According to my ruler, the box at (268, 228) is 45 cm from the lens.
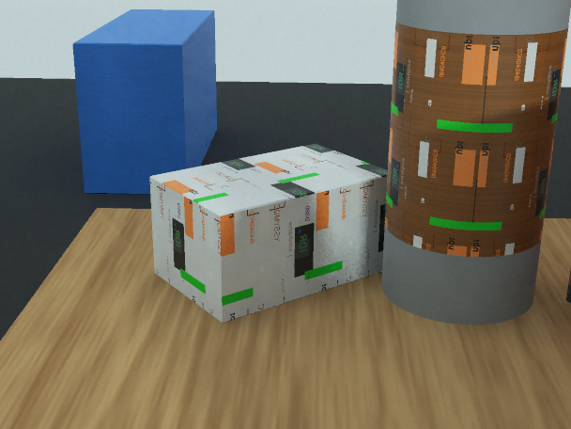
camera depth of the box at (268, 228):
45 cm
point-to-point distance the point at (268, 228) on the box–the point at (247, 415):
11.4 cm
